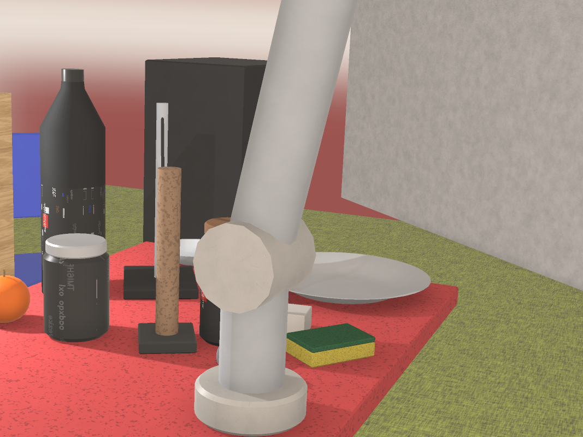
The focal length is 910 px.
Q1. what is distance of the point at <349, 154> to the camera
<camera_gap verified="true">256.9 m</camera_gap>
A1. It looks closer to 256.9 inches, so I'd double-check that 256.9 m.

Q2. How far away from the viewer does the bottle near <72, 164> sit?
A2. Roughly 47.9 inches

